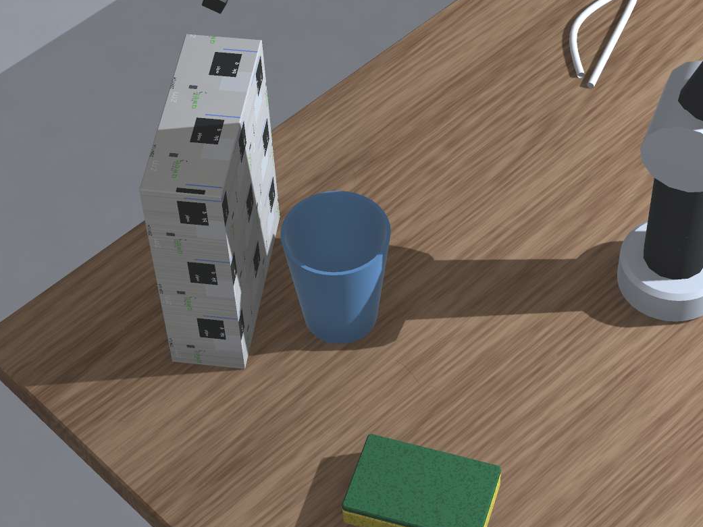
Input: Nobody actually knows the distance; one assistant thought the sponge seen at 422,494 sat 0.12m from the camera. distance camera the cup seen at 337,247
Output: 1.41m
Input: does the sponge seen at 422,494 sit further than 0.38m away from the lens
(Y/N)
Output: Y
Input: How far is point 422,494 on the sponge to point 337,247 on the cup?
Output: 0.23m
